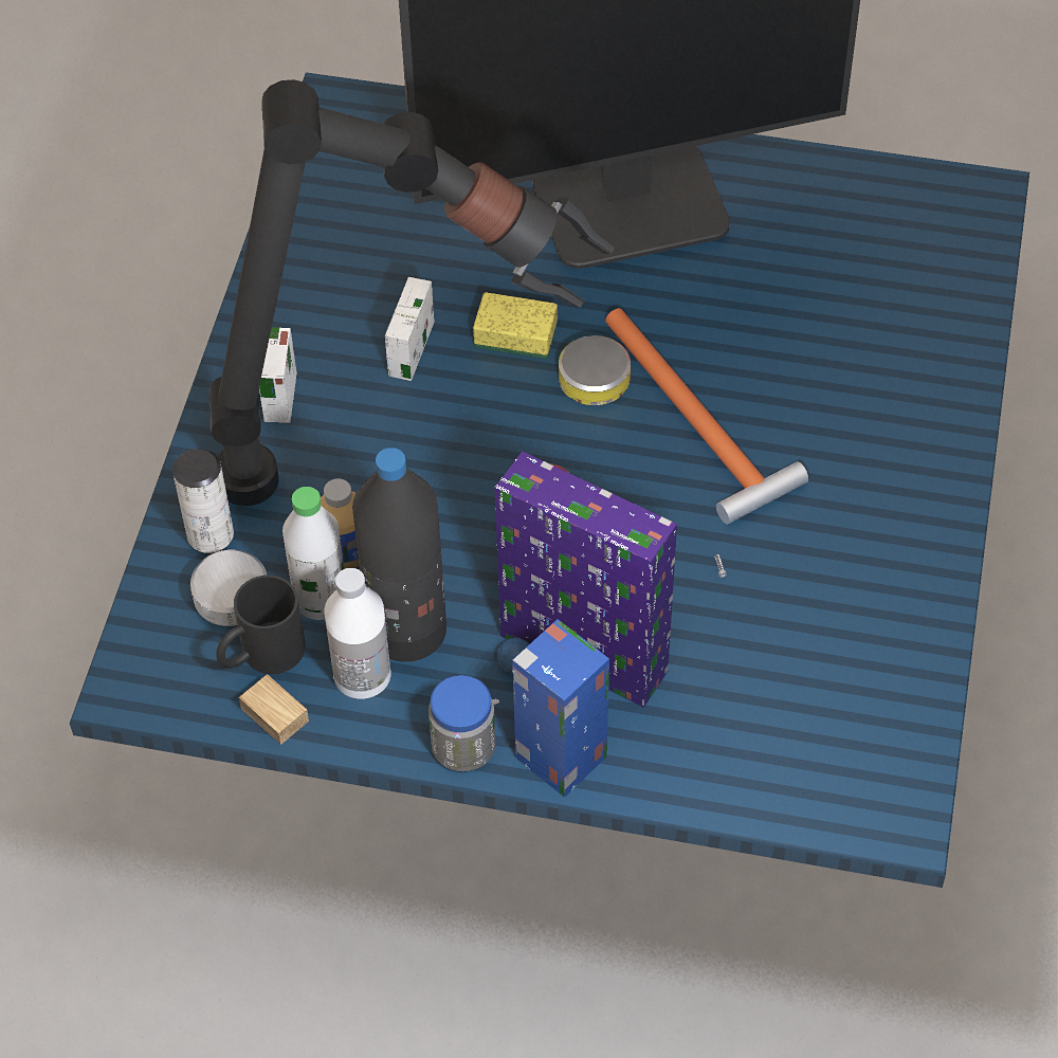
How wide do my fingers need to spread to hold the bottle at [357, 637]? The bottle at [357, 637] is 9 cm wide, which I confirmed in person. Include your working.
True span = 9.0 cm (from the question)
No estimate is needed, so the answer is 9.0 cm.
